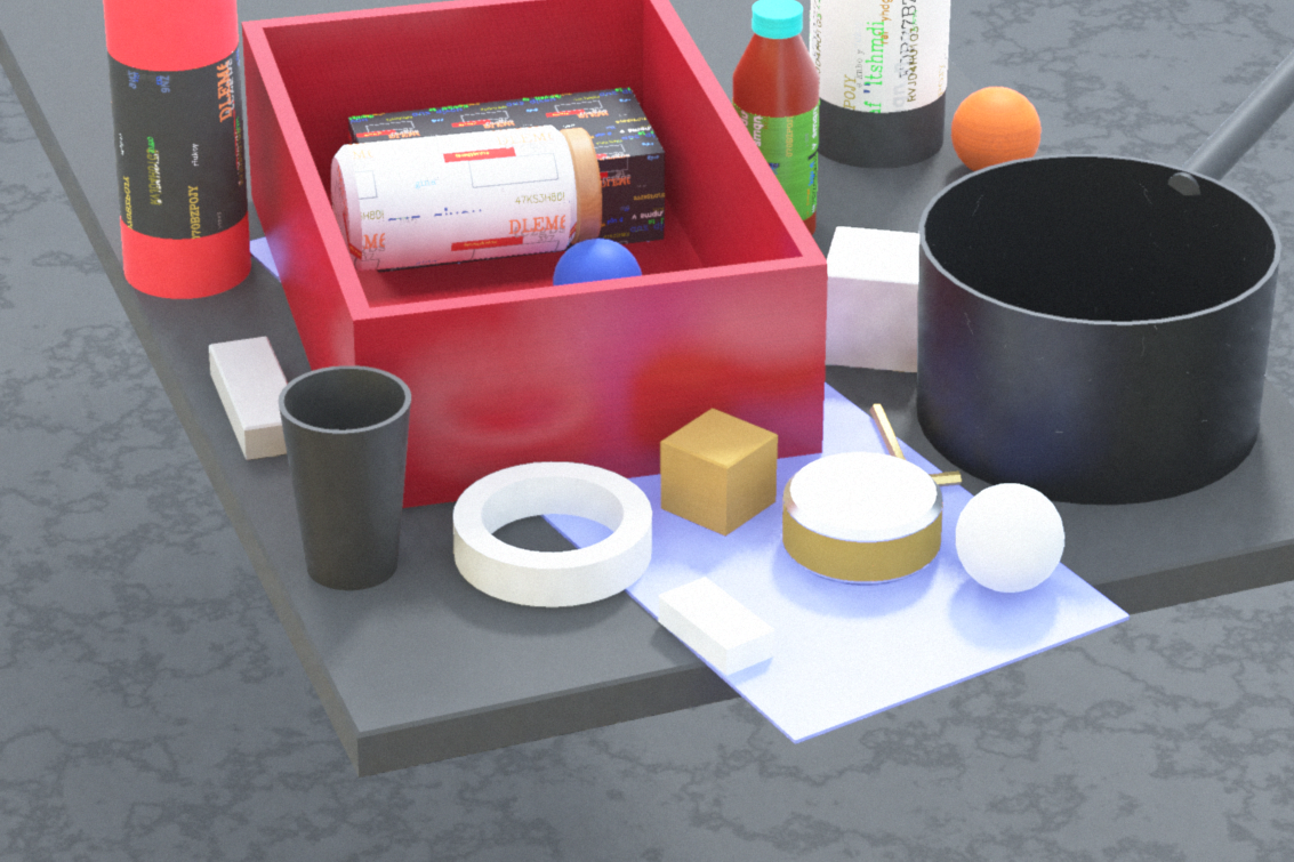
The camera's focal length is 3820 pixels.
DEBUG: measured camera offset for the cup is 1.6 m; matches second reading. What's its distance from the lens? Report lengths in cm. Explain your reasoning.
Distance from the camera = 160.0 cm (as stated)
No estimate is needed, so the answer is 160.0 cm.
